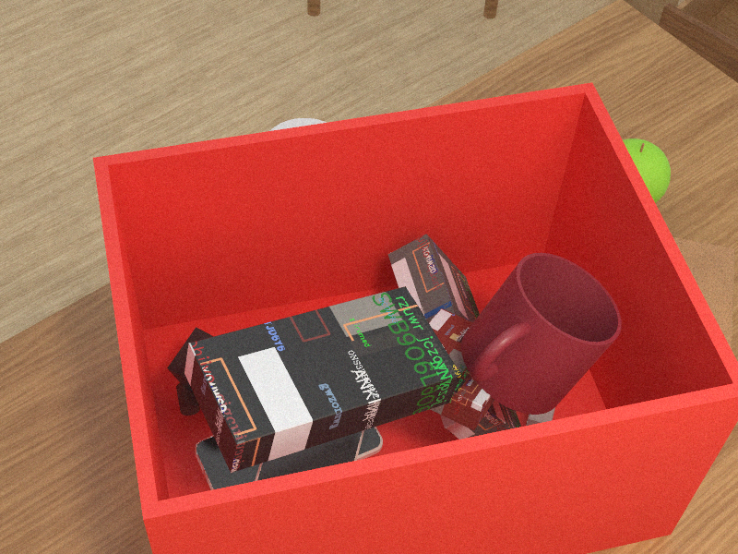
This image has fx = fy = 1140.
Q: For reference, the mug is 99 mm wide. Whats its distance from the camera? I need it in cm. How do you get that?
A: Actual size ≈ 9.9 cm, as given
Edge pixels: (486, 392), (590, 274)
Apparent size = √((590 − 486)² + (392 − 274)²) = 157 px
Distance = focal length × actual size / apparent size = 1140 × 9.9 / 157 = 71.9 cm
